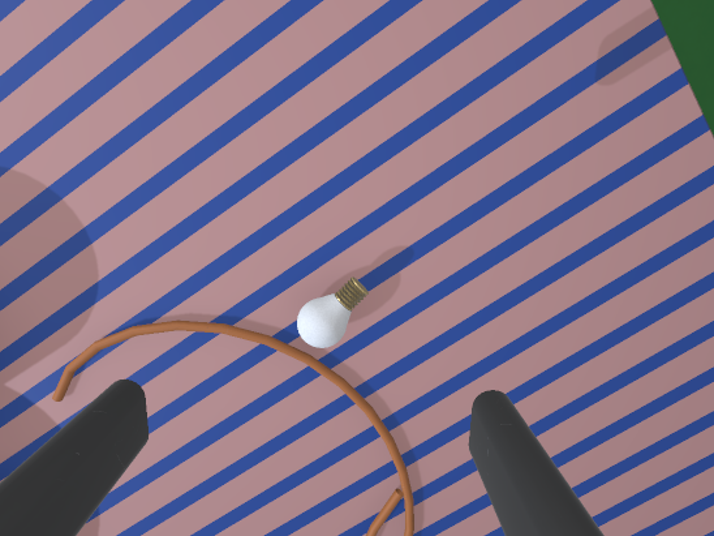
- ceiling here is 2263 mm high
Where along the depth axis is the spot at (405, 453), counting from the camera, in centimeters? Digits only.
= 24.3
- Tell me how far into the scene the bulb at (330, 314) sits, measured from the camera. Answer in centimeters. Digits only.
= 20
